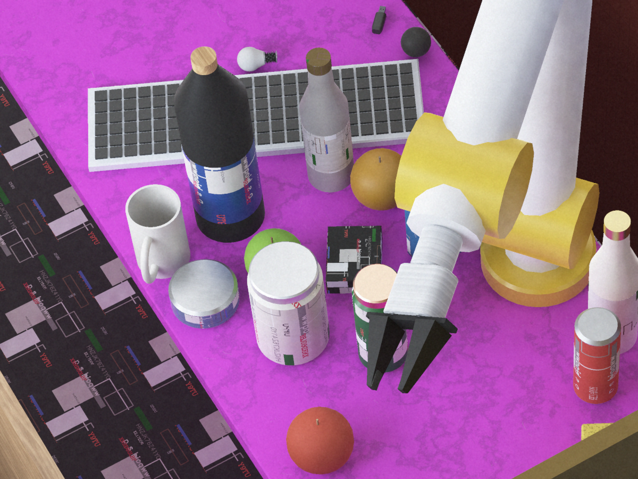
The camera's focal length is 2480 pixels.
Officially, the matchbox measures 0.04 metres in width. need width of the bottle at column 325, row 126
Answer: 0.06 metres
